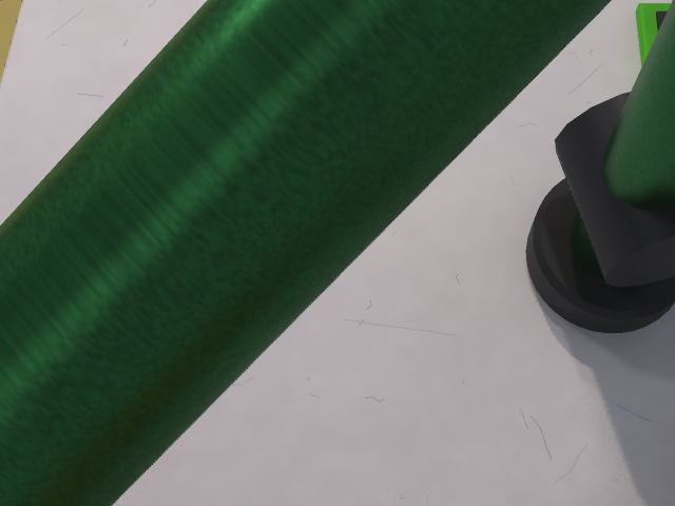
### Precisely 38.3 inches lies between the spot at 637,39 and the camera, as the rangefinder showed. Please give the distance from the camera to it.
38.3 inches

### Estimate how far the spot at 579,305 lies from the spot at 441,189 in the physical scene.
around 6 inches

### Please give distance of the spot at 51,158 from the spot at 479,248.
around 13.9 inches

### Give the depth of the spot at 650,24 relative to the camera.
around 37.7 inches

